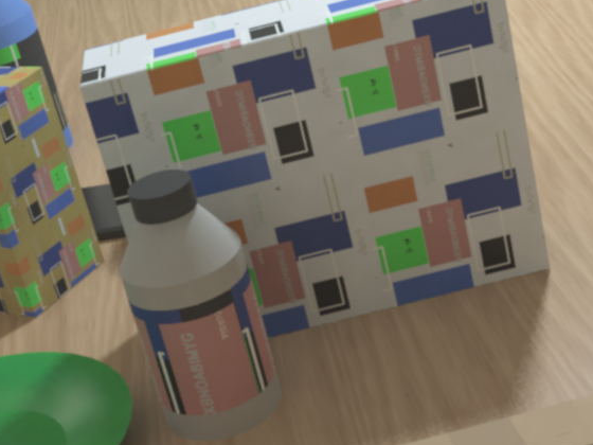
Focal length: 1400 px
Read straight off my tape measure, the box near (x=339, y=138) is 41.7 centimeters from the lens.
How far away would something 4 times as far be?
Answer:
166.8 centimeters
